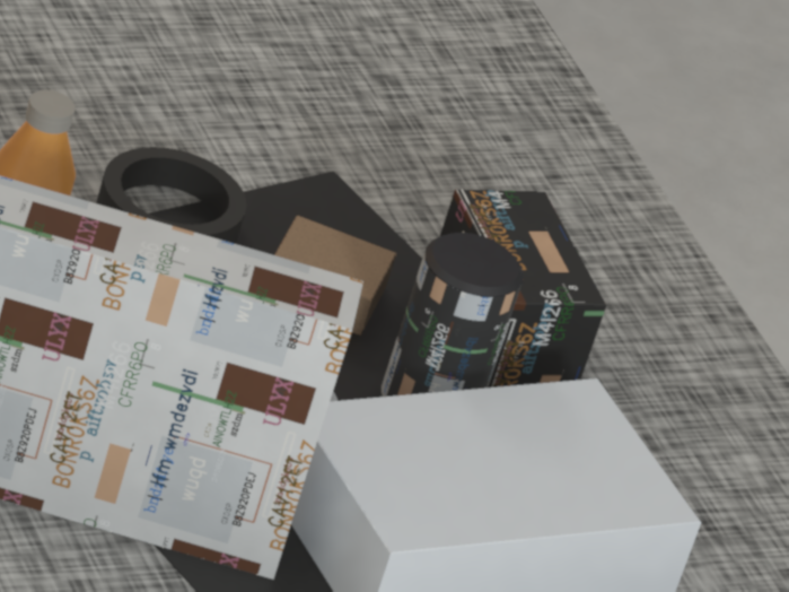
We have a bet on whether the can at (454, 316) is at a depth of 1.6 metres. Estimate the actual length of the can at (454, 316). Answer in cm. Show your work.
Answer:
Depth ≈ 336.1 cm
Edge pixels: (433, 392), (483, 236)
Apparent span = sqrt((483 - 433)^2 + (392 - 236)^2) = 164 px
Focal length ≈ 5150 px
True span = depth * apparent span / focal length = 336.1 * 164 / 5150 = 10.7 cm
